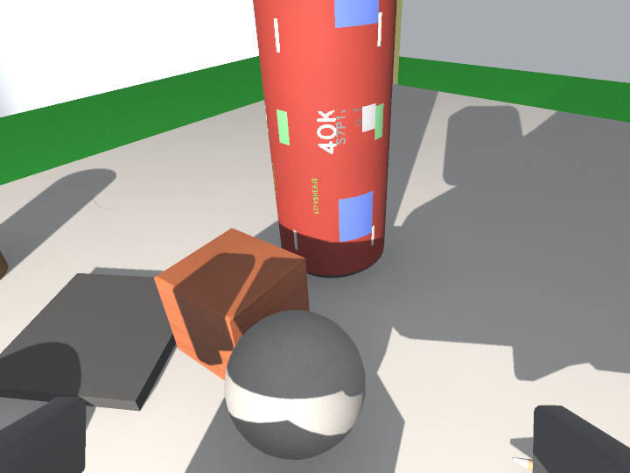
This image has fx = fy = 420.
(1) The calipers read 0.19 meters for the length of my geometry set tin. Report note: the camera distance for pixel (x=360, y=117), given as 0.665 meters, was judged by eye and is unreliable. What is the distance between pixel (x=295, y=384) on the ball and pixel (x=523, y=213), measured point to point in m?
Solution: About 0.191 meters.
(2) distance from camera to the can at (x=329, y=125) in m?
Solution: About 0.155 meters.
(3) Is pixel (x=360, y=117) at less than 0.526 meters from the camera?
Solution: Yes.
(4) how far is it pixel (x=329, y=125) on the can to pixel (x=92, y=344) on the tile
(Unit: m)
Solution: About 0.126 meters.
